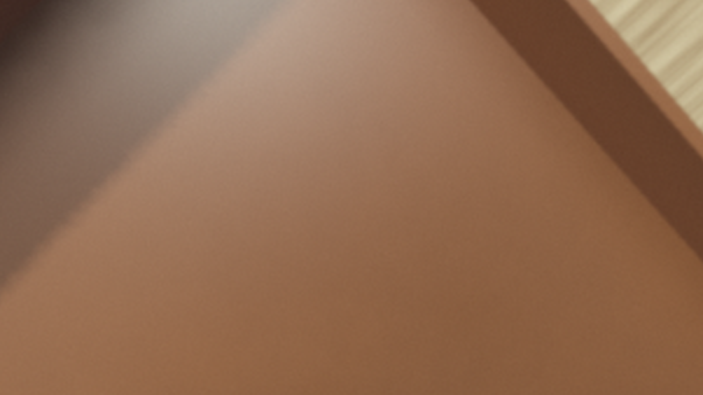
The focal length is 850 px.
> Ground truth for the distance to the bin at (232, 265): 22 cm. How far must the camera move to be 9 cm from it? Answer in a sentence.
It works out to 13 cm.
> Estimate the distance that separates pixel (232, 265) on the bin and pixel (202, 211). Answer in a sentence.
The vector from pixel (232, 265) on the bin to pixel (202, 211) has a length of 1.6 cm.
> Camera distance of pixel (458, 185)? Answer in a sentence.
Relative to the camera, pixel (458, 185) sits at a depth of 22 cm.
